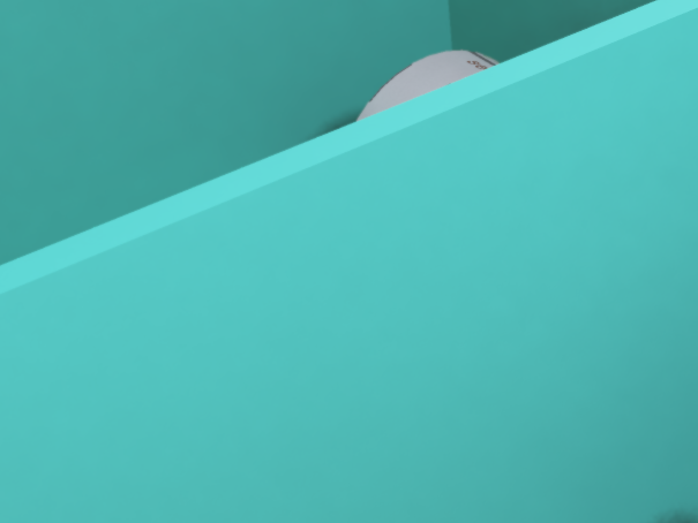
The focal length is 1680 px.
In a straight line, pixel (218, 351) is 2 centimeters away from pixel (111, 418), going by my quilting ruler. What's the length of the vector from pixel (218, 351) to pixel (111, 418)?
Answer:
I get 2 centimeters.
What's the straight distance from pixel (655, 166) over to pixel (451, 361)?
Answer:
It comes to 5 centimeters.
